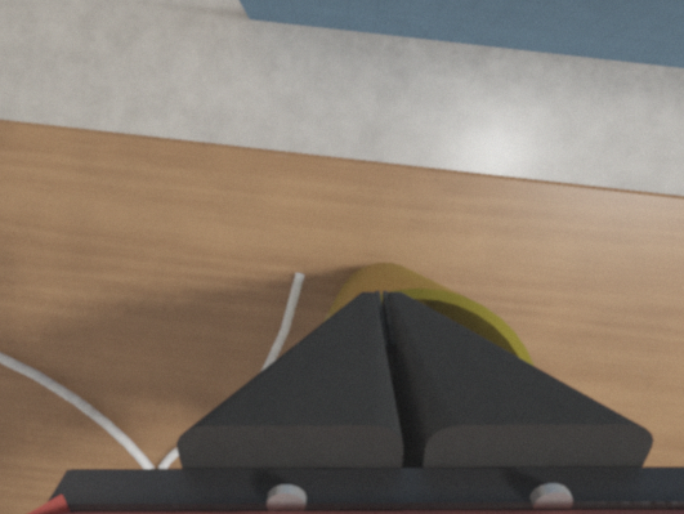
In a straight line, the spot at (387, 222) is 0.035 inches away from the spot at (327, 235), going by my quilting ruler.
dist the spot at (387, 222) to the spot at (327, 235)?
That 0.035 inches doesn't fit this picture. I'd estimate 1.3 inches.
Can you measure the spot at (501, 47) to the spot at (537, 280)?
Somewhere around 38.1 inches.
